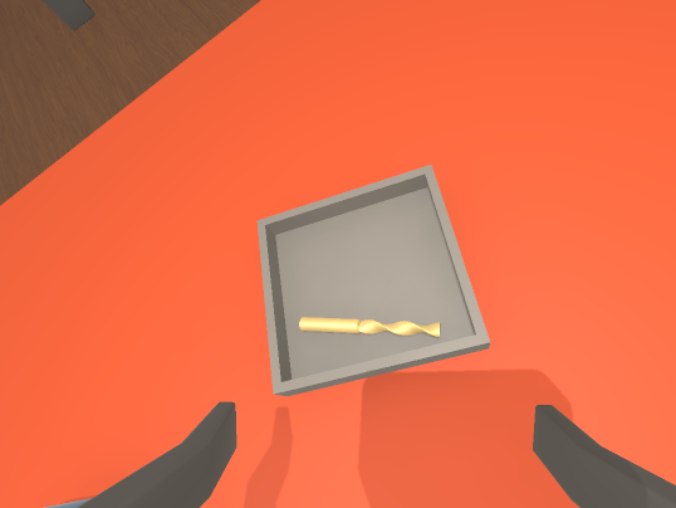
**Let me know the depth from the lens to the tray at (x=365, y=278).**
7.7 in

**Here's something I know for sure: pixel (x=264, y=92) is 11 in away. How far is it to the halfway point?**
5.5 in

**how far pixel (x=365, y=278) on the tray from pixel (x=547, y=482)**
4.5 in

